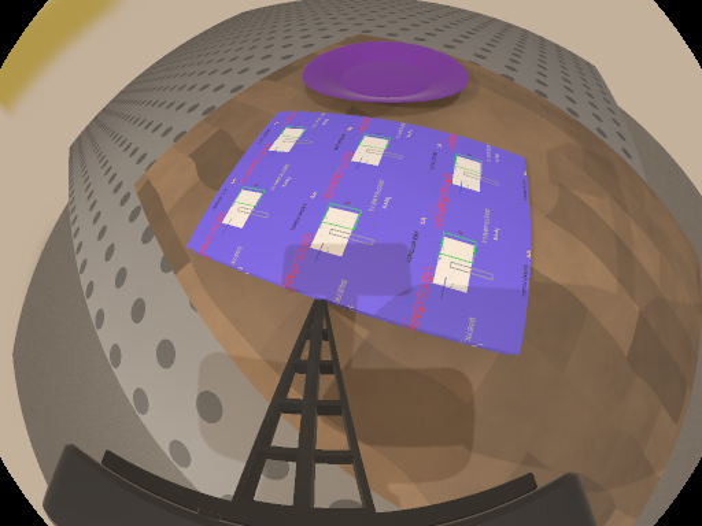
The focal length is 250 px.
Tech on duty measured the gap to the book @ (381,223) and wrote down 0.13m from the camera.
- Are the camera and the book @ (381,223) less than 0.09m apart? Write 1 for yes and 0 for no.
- 0
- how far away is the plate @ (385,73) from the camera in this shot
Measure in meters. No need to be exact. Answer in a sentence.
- The depth is 0.21m.
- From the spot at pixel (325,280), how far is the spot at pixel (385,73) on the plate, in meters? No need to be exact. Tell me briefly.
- 0.23m
